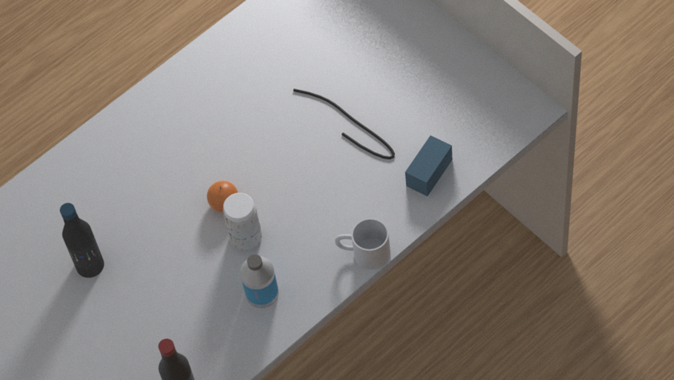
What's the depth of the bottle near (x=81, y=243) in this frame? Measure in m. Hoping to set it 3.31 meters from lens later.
3.54 meters

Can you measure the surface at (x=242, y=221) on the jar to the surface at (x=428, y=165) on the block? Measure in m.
0.41 meters

